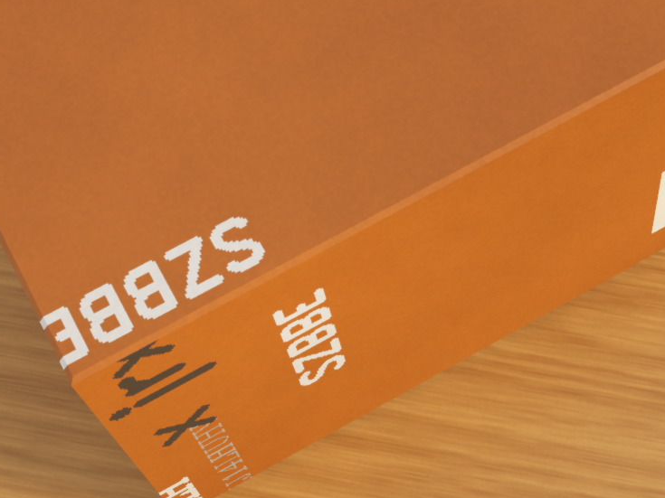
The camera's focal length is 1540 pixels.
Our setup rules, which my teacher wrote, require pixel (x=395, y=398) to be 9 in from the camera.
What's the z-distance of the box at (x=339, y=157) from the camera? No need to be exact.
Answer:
9 in
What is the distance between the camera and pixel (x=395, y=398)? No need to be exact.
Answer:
11 in
